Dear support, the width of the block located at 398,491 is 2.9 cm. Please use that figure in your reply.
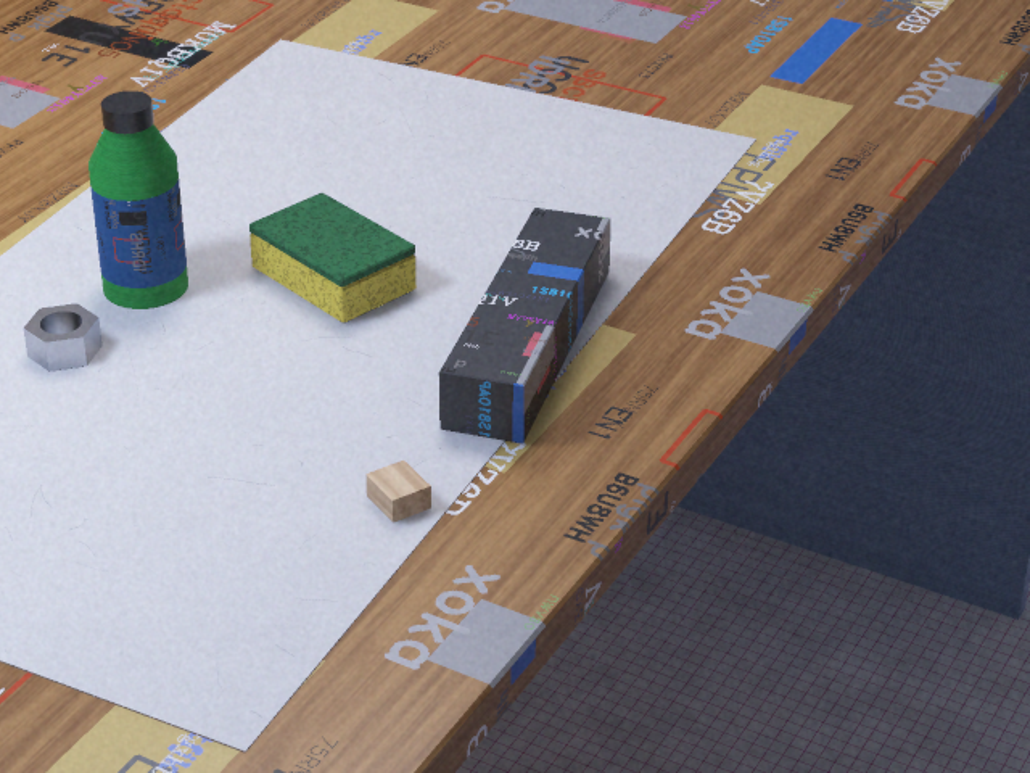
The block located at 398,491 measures 2.9 cm across.
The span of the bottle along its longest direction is 13.5 cm.
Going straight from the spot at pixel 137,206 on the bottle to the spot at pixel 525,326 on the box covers 24.5 cm.
